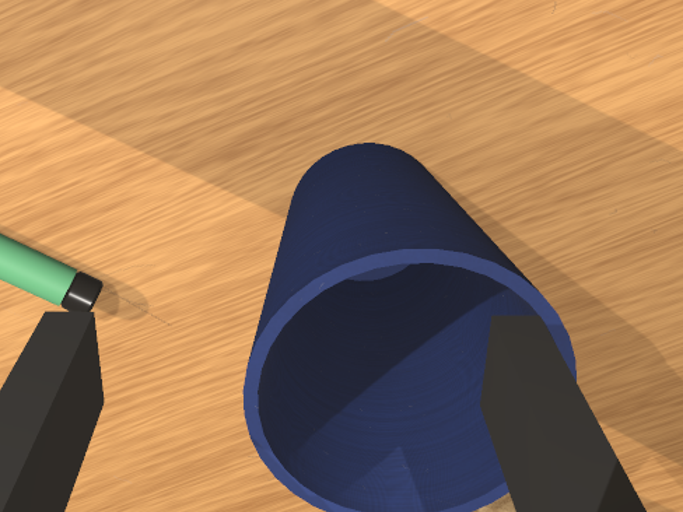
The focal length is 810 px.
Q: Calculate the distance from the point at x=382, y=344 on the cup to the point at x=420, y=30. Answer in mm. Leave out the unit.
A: 91
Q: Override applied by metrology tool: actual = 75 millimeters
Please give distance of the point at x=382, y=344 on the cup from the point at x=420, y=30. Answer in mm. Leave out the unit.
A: 75
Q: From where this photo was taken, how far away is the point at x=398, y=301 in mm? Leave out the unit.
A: 206
